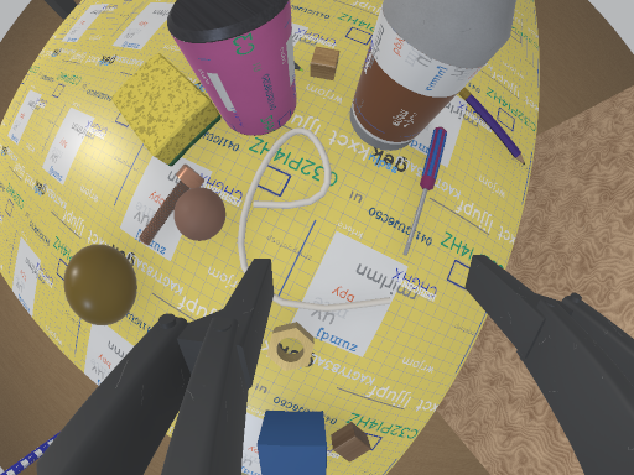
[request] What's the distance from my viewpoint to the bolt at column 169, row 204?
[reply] 190 mm
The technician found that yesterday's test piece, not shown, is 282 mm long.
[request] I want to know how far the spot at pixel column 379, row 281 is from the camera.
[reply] 208 mm
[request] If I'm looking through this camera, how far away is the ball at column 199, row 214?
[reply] 168 mm
